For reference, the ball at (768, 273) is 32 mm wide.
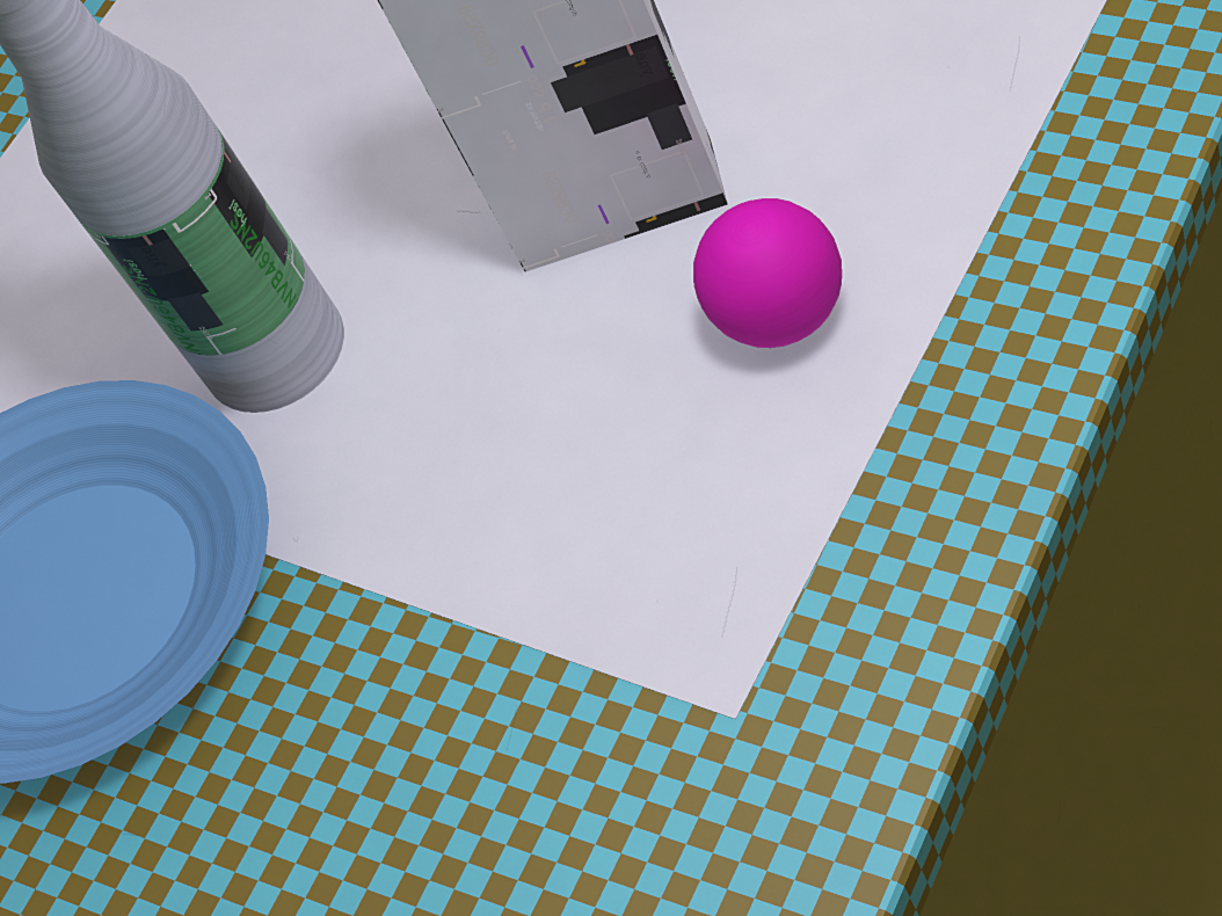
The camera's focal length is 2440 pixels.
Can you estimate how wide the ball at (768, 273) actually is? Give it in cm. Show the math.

Real size ≈ 3.2 cm (your figure)
Answer: 3.2 cm
